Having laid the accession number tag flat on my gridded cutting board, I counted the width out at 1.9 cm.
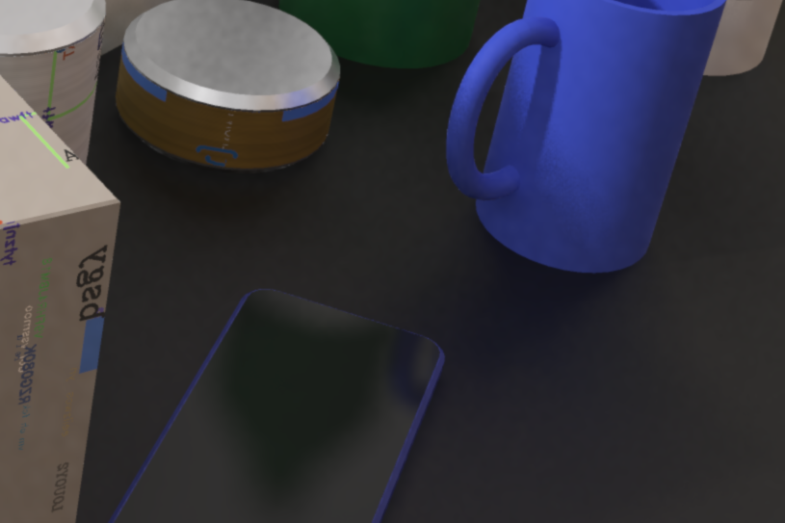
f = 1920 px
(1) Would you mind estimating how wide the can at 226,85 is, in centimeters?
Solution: 8.3 cm
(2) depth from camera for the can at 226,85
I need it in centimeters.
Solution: 72.1 cm
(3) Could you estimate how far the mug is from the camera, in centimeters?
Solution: 68.7 cm
